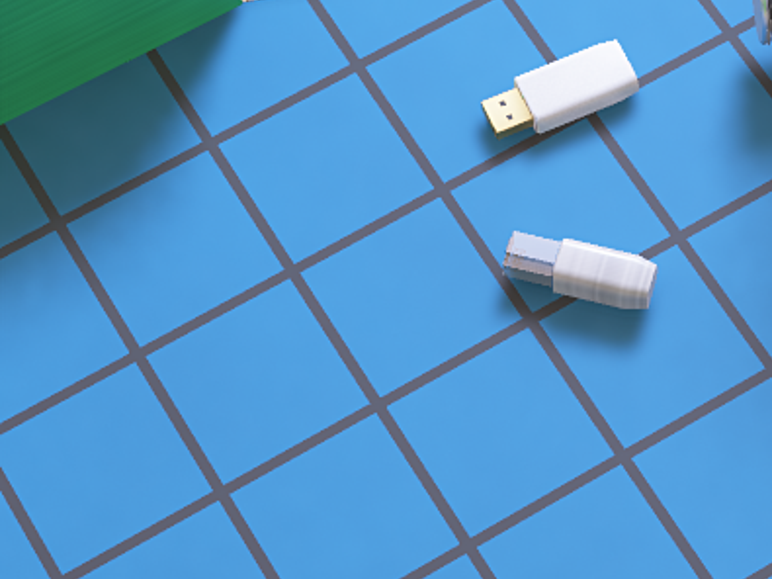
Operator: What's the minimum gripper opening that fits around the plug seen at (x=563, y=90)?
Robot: 18 mm.
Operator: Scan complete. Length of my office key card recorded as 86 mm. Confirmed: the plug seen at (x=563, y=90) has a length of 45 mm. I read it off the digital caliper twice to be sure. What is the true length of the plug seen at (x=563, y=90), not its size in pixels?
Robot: 45 mm.
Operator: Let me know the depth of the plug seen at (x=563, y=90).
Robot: 799 mm.
